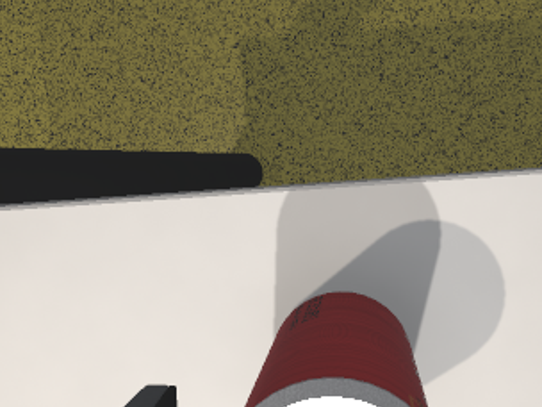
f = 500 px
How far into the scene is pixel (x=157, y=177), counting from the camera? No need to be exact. Around 56 cm
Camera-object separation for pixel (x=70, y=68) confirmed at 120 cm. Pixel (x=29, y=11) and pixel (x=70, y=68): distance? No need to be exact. Around 15 cm
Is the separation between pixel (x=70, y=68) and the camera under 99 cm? No
